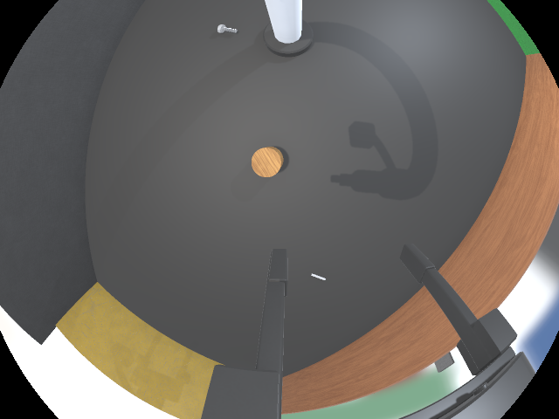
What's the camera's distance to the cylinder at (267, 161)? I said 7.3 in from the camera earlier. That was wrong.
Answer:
11.8 in
